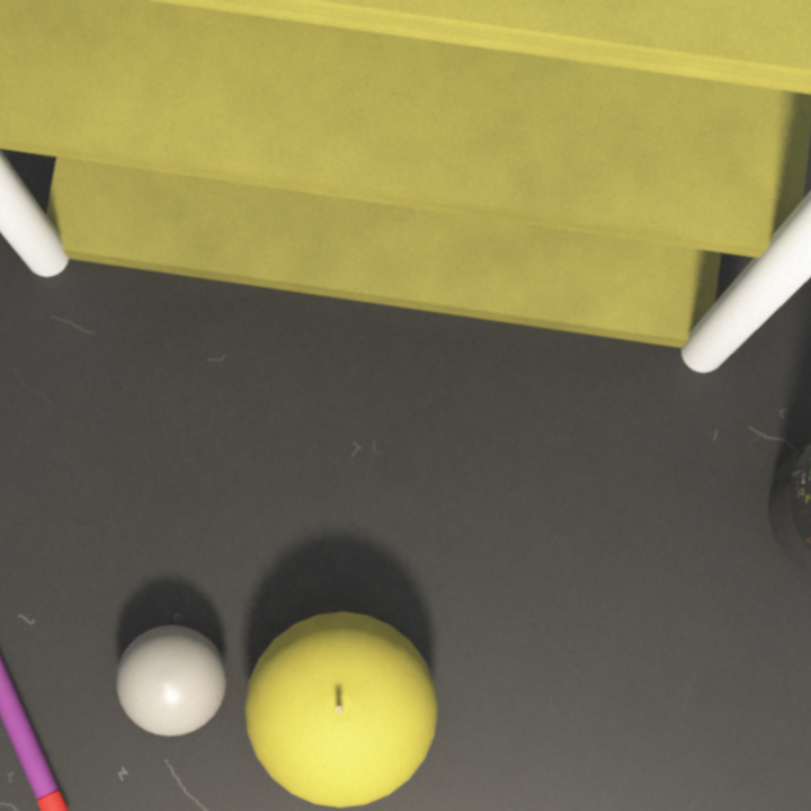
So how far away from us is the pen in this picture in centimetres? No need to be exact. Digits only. 73
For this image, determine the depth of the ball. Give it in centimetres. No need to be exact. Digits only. 70
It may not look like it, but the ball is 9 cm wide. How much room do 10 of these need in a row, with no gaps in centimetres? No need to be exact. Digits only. 90
